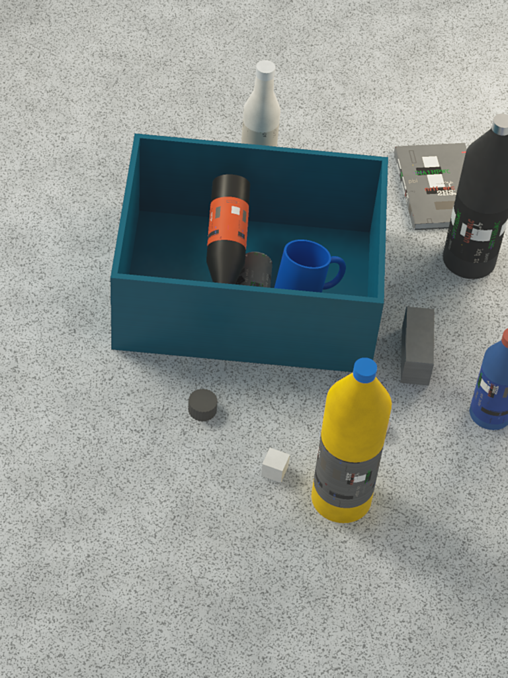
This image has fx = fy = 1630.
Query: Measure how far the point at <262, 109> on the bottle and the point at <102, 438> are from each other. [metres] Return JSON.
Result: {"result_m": 0.61}
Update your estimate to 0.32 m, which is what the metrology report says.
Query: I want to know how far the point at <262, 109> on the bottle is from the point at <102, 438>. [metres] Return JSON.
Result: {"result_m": 0.32}
